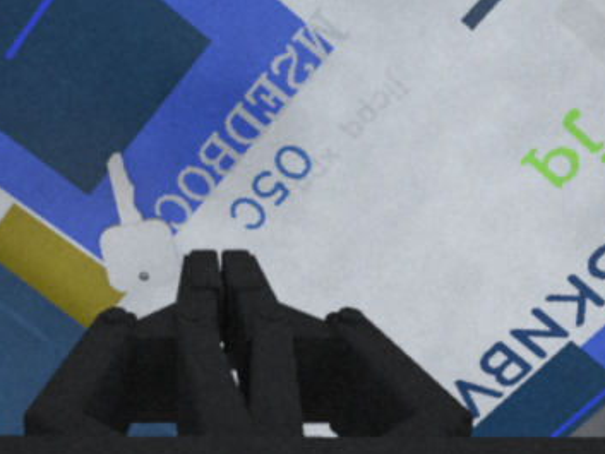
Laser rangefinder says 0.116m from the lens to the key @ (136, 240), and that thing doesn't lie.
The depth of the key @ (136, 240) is 0.116m.
